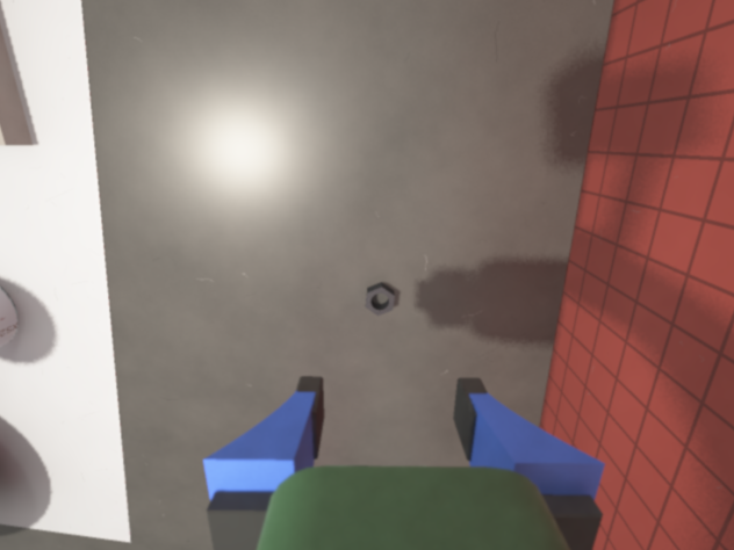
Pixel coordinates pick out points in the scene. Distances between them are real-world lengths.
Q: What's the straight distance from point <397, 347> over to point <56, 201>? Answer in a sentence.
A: It's about 257mm.
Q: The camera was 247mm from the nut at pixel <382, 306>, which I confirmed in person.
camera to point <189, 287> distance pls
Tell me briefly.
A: Depth: 251mm.
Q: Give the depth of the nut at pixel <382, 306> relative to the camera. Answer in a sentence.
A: It's 247mm.
